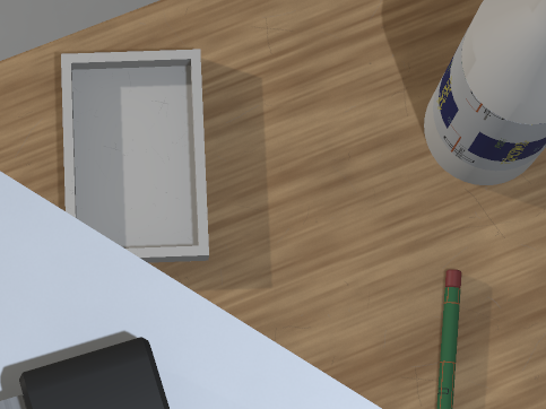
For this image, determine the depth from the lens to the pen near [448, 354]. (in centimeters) ~117.5 centimetres.
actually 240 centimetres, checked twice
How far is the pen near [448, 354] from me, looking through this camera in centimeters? 240 centimetres.
